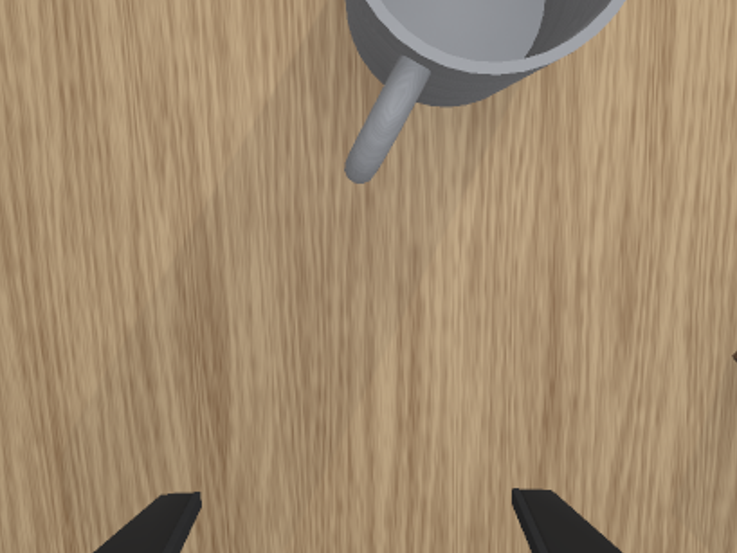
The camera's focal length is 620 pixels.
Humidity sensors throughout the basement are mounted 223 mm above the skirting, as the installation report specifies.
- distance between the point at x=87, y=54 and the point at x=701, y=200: 246 mm
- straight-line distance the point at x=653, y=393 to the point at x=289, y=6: 215 mm
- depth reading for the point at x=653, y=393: 264 mm
